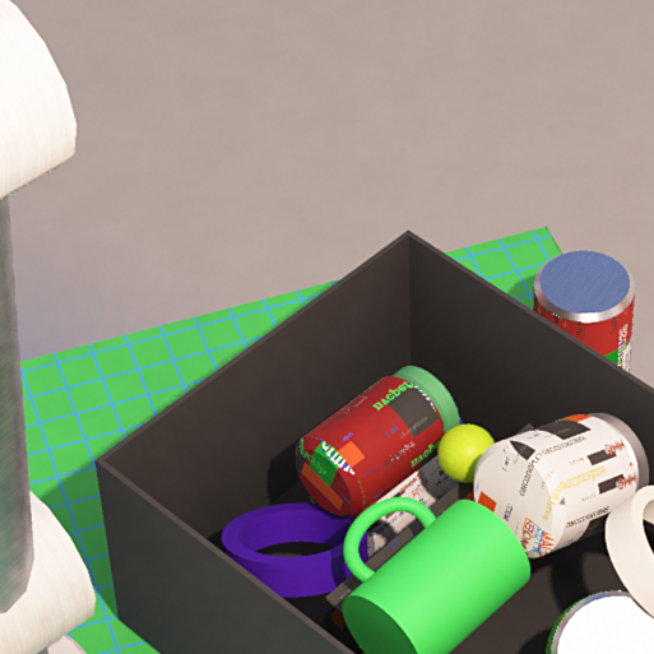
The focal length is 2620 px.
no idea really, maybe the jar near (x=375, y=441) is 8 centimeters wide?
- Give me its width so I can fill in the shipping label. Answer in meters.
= 0.06
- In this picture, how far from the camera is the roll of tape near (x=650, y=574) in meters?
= 1.65
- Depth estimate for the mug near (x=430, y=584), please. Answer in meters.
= 1.67
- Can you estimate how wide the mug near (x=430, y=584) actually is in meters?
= 0.12
